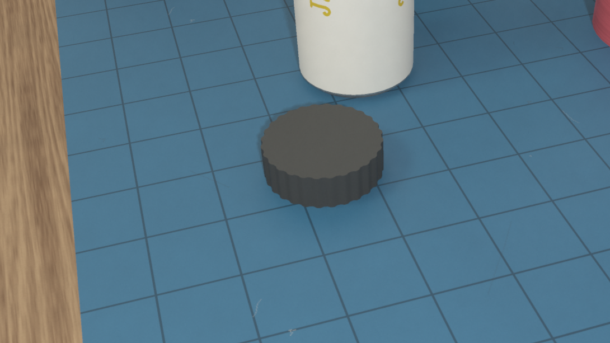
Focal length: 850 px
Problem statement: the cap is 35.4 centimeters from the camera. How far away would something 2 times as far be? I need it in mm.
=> That comes to 708mm.
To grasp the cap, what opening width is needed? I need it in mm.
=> 50mm wide.
